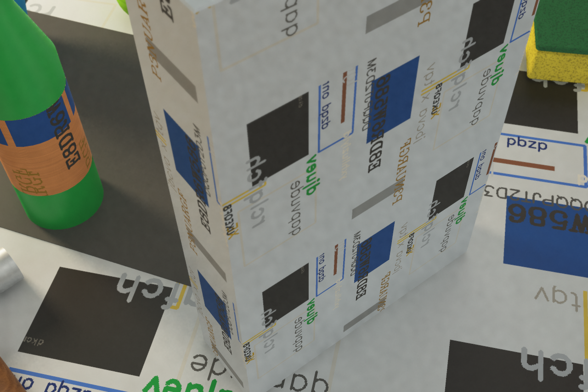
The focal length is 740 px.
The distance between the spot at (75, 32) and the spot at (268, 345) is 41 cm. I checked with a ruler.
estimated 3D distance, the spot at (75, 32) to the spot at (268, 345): 41 cm
